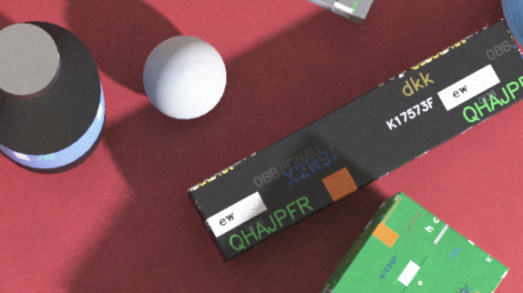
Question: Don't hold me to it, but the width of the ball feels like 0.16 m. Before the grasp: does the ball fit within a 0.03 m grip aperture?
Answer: no

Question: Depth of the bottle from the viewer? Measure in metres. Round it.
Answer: ~0.89 m

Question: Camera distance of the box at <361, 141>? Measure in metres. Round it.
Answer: ~1.06 m

